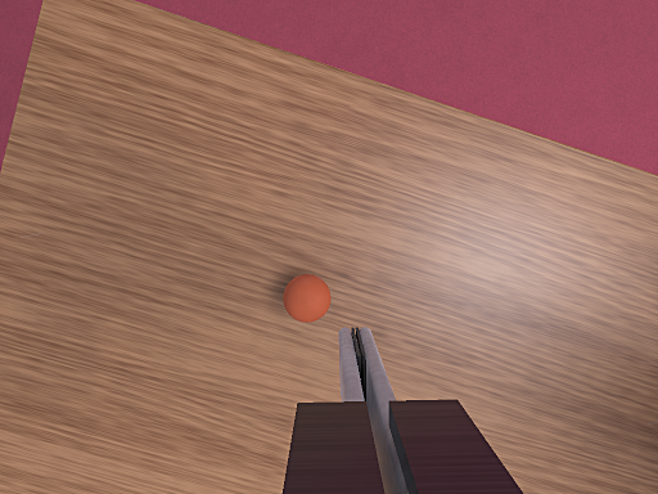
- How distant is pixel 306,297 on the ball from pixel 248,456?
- ~17 cm
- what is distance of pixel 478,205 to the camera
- ~31.1 cm
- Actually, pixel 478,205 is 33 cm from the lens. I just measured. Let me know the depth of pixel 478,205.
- 33 cm
